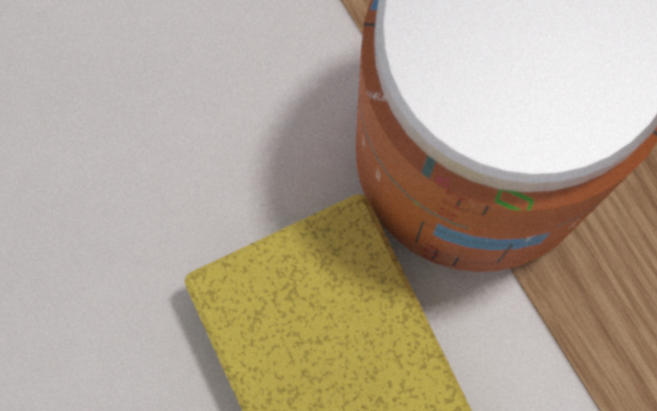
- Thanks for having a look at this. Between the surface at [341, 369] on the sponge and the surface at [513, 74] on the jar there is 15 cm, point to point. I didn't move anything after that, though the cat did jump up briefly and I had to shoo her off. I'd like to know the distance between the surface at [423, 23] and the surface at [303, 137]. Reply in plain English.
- 16 cm
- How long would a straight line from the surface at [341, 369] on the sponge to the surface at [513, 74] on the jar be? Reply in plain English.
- According to the information above, 15 cm.
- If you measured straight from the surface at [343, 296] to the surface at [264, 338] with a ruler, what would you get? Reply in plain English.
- 3.2 cm
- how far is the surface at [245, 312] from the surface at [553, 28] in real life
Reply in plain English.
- 16.7 cm
